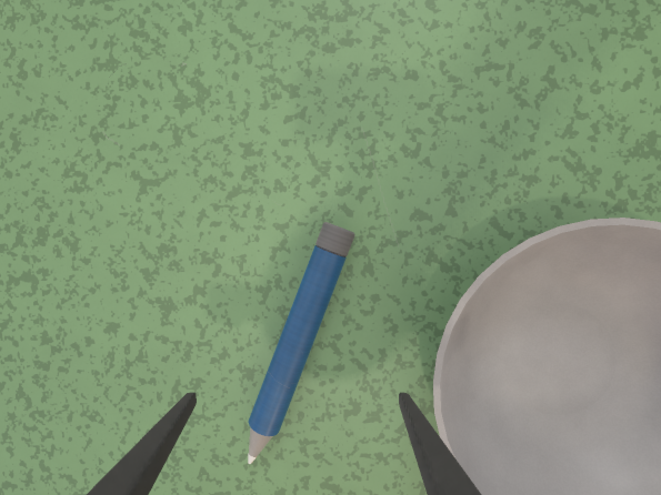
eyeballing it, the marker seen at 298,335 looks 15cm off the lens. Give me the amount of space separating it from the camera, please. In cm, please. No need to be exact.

19cm

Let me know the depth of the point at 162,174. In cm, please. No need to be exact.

20cm

